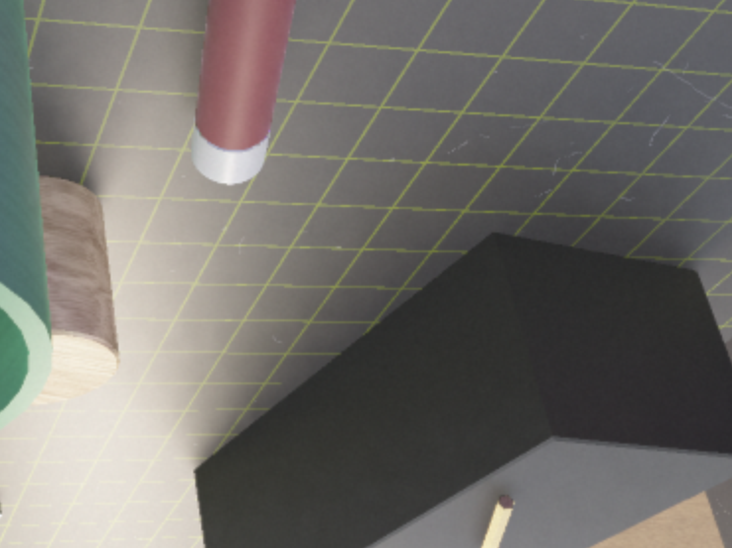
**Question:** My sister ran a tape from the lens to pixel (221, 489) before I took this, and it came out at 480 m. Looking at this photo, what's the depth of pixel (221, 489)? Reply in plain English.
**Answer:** About 480mm, going by the photo. Is 480 m a typo?

